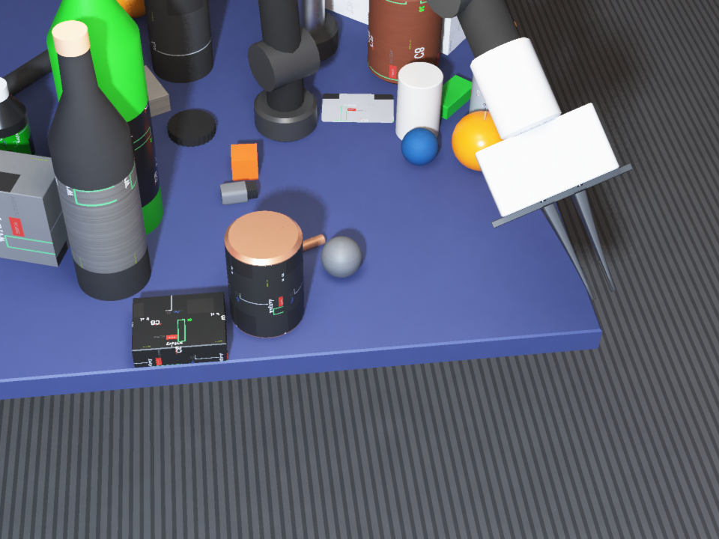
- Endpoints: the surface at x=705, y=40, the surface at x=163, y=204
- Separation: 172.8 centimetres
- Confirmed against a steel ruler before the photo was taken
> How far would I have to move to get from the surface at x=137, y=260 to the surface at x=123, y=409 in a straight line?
It comes to 78 centimetres.
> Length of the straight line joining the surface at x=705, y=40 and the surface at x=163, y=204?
172.8 centimetres, going by the figure you gave.
